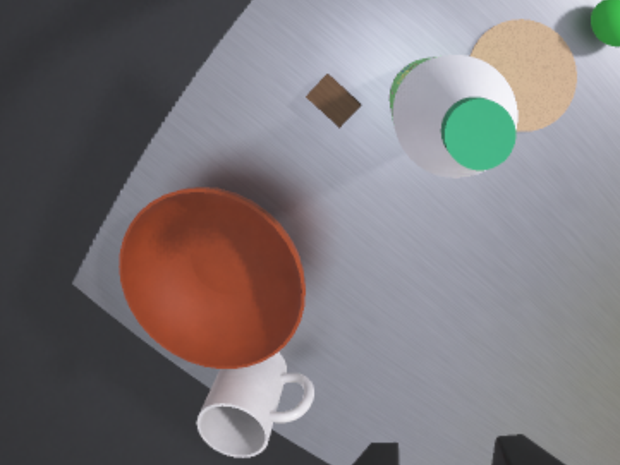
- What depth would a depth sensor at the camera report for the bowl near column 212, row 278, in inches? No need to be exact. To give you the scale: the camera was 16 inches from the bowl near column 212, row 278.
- The depth is 16 inches.
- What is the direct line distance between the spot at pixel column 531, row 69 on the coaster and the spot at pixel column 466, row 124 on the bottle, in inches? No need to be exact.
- I get 8 inches.
